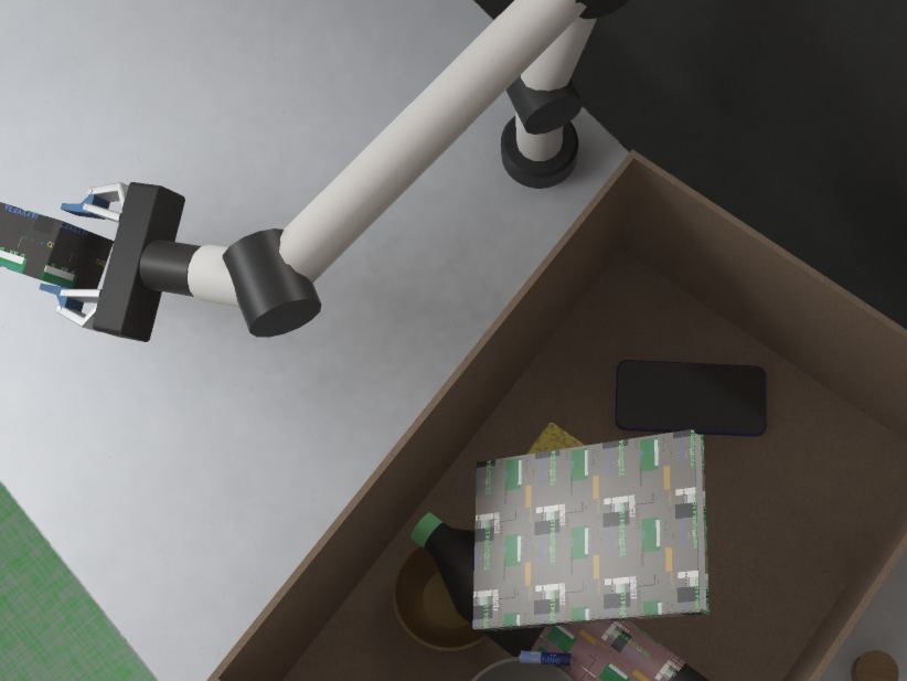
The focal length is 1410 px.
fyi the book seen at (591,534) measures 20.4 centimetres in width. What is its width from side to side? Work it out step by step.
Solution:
Physical span ≈ 20.4 cm (as stated)
So the width is 20.4 cm.
